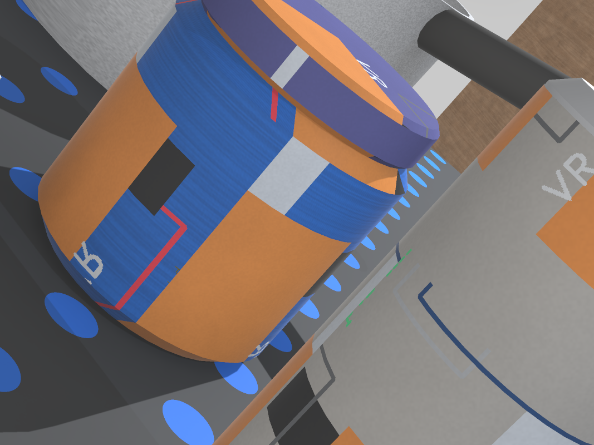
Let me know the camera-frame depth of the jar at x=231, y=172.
about 27.1 cm
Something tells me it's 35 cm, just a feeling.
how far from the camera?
about 27.1 cm
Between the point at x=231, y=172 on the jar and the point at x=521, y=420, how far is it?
about 12.3 cm
